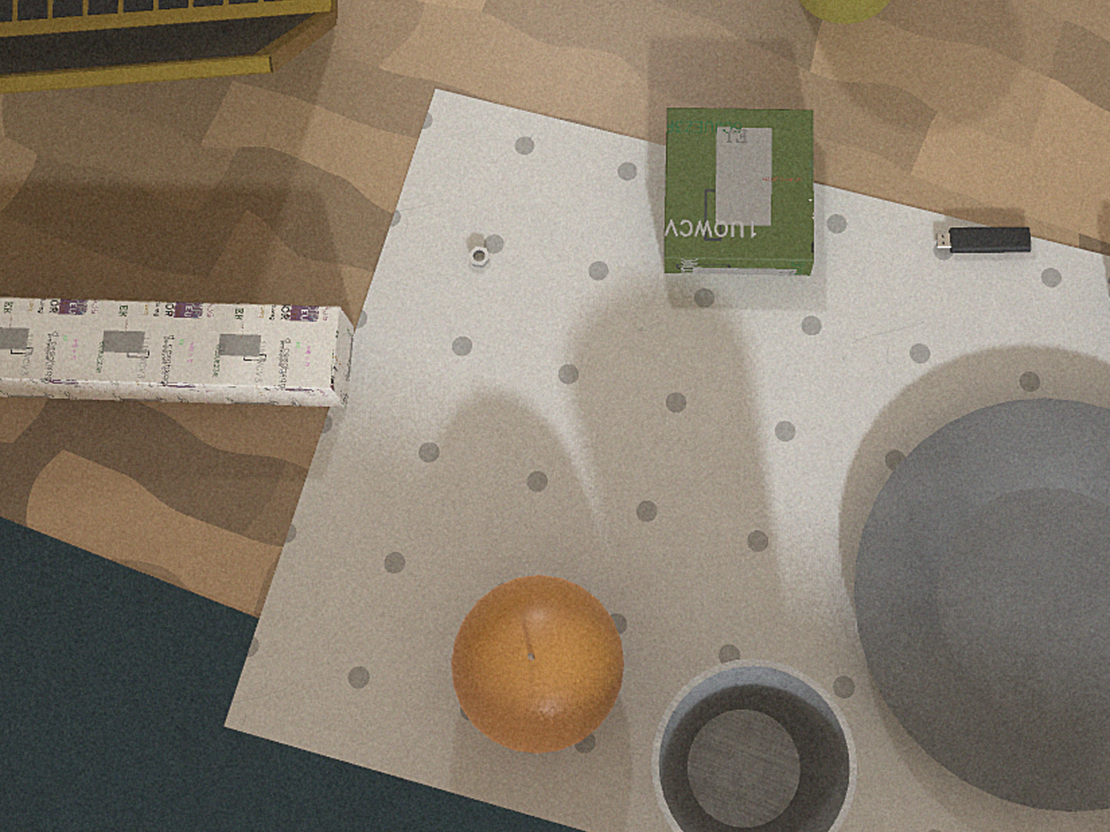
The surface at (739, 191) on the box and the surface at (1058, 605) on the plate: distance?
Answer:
roughly 25.4 centimeters
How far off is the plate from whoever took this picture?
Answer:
roughly 83.7 centimeters
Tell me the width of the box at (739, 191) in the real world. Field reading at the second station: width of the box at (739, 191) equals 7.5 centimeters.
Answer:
7.5 centimeters
